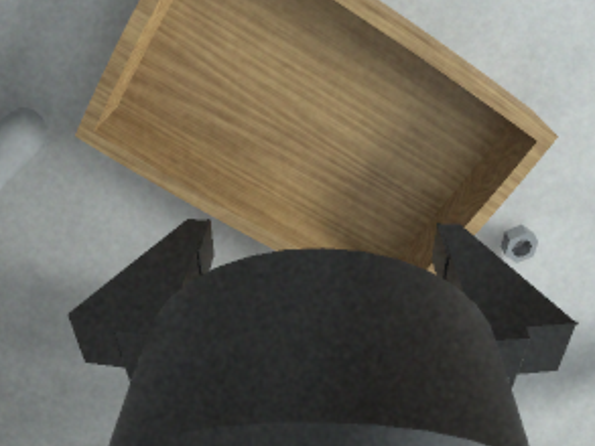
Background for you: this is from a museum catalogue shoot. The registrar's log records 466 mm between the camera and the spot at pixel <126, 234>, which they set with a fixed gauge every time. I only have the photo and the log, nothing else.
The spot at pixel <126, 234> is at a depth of 466 mm.
